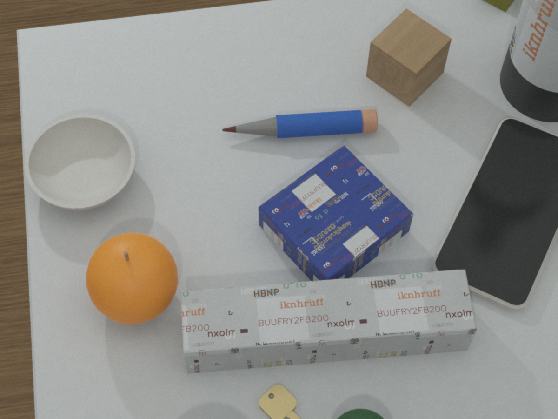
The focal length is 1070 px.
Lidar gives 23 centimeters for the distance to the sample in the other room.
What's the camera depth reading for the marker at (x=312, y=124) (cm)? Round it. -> 82 centimeters
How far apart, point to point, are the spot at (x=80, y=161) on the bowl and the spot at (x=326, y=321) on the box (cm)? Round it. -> 24 centimeters
